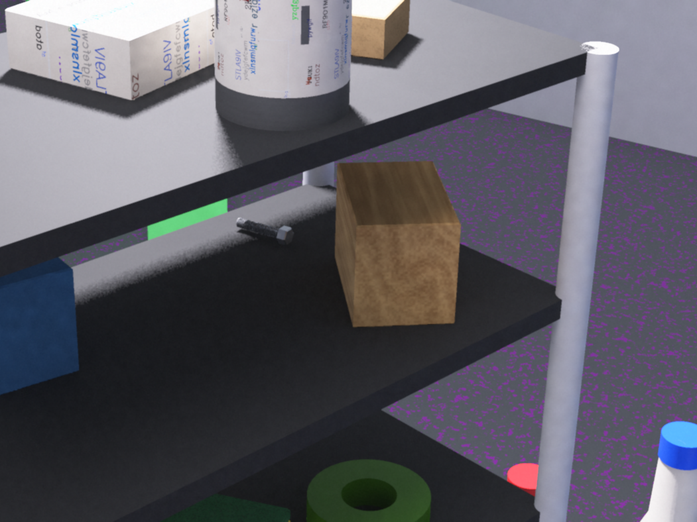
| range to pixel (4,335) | 70.9 centimetres |
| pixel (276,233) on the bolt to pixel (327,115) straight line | 22.3 centimetres |
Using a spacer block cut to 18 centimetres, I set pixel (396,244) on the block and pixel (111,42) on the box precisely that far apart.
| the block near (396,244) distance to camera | 75.4 centimetres |
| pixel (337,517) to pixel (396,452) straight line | 10.1 centimetres |
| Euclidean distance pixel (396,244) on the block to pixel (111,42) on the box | 18 centimetres |
